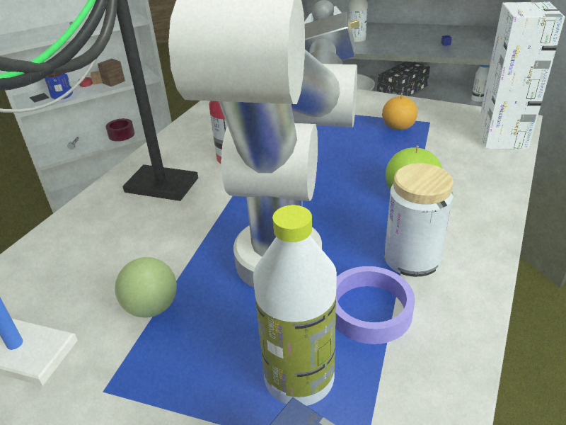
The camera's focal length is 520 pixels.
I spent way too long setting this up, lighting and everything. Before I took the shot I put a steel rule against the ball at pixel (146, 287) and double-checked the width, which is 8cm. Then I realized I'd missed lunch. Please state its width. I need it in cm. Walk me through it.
Real size = 8.0 cm (as stated)
There's nothing to calculate: the width is 8.0 cm.
